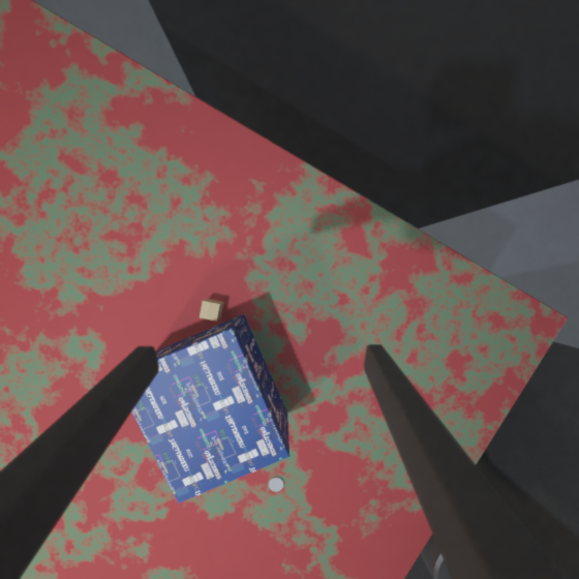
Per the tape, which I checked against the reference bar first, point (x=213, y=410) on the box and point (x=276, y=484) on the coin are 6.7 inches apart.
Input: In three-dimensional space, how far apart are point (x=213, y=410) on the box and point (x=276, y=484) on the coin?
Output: Straight line: 6.7 inches.
